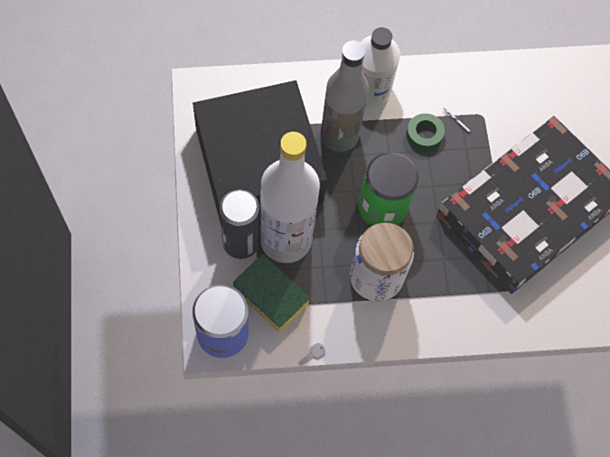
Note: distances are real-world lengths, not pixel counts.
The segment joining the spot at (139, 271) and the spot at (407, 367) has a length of 2 ft.
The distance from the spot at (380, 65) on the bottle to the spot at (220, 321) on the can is 1.5 ft.
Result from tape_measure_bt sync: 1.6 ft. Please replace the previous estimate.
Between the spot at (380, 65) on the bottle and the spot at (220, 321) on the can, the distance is 1.6 ft.
